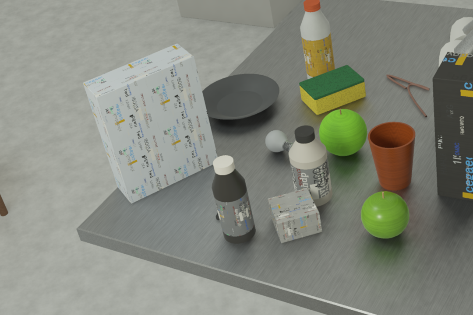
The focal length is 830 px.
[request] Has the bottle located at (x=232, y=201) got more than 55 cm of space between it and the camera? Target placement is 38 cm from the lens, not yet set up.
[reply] yes
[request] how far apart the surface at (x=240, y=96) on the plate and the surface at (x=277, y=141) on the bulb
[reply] roughly 22 cm
